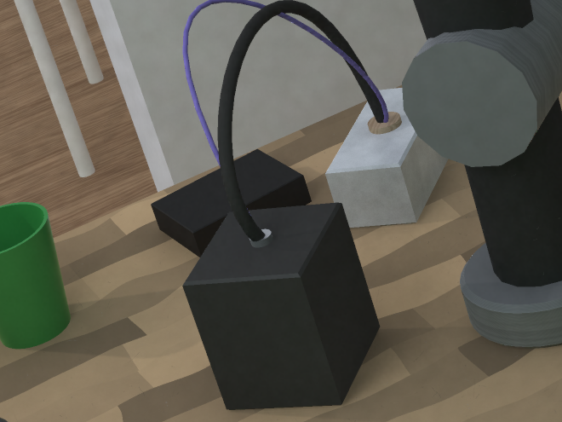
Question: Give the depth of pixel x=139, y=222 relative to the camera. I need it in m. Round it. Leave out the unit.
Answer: 1.8

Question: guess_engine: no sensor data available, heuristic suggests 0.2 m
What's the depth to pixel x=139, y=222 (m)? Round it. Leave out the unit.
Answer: 1.8

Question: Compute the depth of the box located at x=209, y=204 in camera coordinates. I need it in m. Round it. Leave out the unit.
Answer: 1.7

